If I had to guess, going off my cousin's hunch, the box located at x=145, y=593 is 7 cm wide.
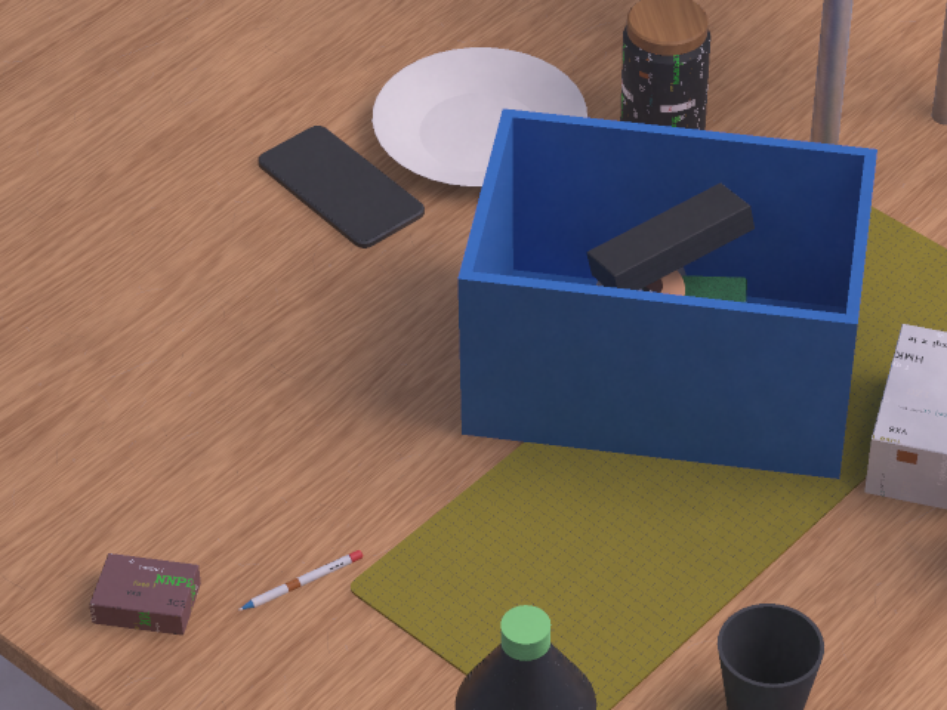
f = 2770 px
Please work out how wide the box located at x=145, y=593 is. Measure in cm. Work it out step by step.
Distance ≈ 204.5 cm
Endpoints: (94, 587), (194, 600)
Apparent size = sqrt((194 - 94)^2 + (600 - 587)^2) = 101 px
Actual size = distance * apparent size / focal length = 204.5 * 101 / 2770 = 7.5 cm
